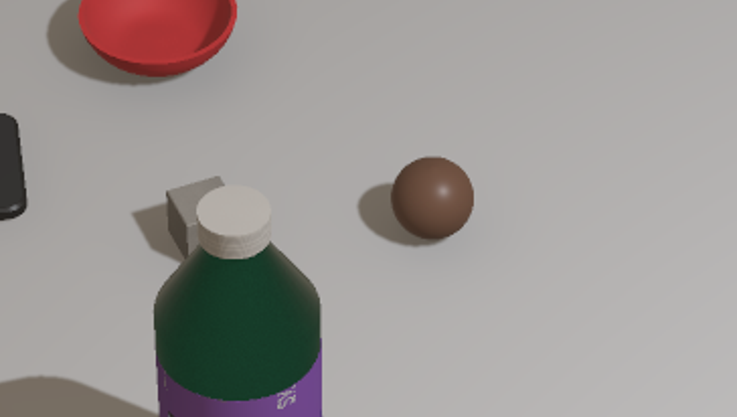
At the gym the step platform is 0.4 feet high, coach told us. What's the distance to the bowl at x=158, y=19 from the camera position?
5.5 feet
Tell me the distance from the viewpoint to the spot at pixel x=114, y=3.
5.5 feet
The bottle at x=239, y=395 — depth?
4.4 feet
